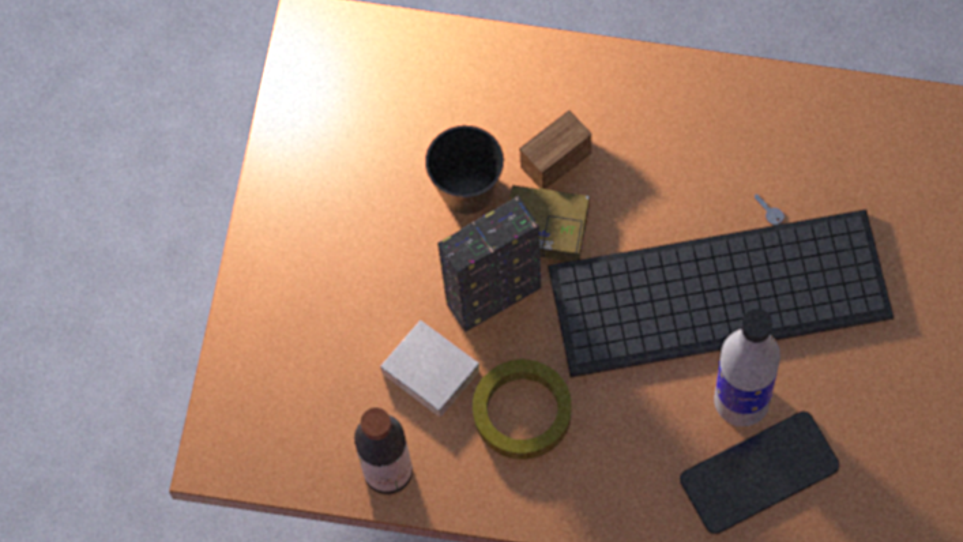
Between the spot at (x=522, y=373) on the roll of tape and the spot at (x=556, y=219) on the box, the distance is 0.18 meters.
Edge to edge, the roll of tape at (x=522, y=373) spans 0.1 meters.
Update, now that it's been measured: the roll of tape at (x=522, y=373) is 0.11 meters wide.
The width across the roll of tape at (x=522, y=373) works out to 0.11 meters.
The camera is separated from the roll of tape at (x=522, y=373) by 2.63 meters.
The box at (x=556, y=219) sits 2.69 meters from the camera.
